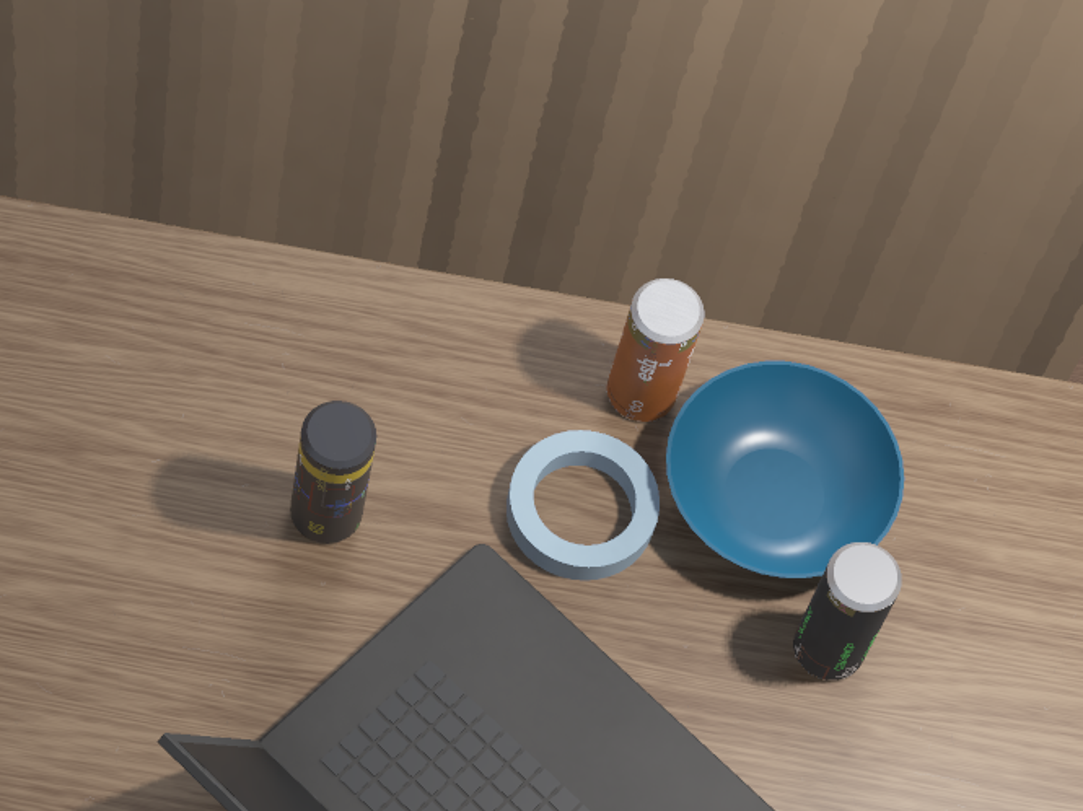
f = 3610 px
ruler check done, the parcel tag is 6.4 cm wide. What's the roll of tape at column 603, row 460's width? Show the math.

Distance ≈ 263.1 cm
Endpoints: (509, 487), (655, 523)
Apparent size = sqrt((655 - 509)^2 + (523 - 487)^2) = 150 px
Real size = distance * apparent size / focal length = 263.1 * 150 / 3610 = 10.9 cm
